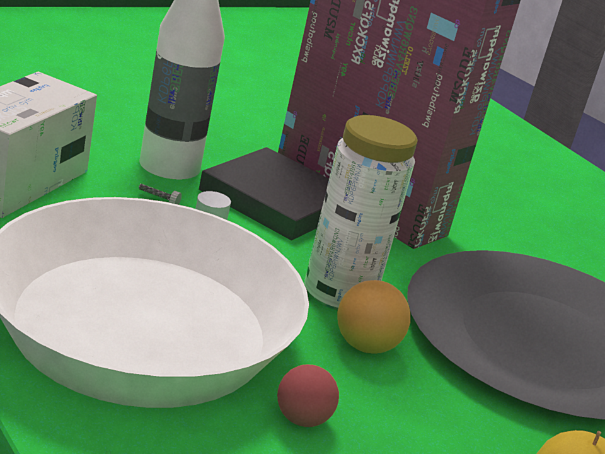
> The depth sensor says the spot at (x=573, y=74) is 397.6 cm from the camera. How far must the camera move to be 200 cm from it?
197.6 cm
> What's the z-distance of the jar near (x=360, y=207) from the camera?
~107.9 cm
